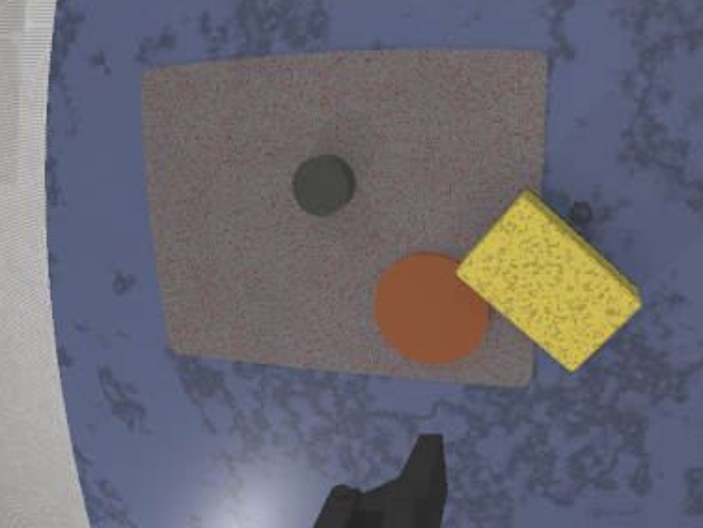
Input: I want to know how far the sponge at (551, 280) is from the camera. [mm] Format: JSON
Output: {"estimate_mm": 396}
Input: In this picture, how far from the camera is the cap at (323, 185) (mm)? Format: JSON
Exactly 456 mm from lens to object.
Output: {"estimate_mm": 456}
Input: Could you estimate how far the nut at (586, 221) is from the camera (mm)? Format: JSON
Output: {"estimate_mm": 408}
